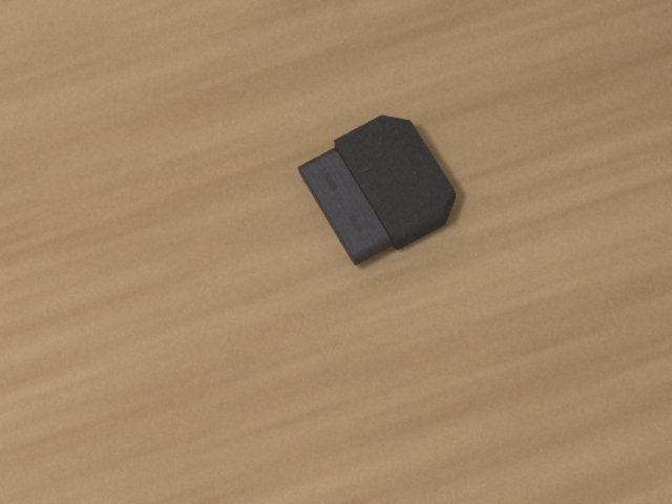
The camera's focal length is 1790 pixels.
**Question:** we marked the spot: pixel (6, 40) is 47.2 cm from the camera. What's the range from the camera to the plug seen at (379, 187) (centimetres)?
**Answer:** 43.9 cm

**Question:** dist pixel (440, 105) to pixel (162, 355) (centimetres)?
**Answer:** 9.5 cm

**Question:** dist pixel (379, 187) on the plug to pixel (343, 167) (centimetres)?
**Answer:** 1.1 cm

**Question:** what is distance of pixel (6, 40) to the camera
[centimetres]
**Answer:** 47.2 cm

